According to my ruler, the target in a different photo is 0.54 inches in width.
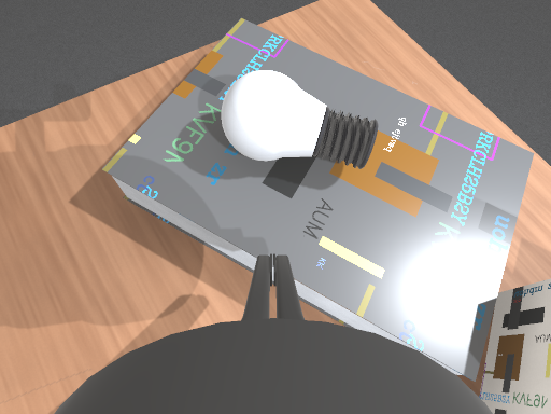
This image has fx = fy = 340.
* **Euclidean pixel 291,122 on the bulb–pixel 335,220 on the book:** 2 inches
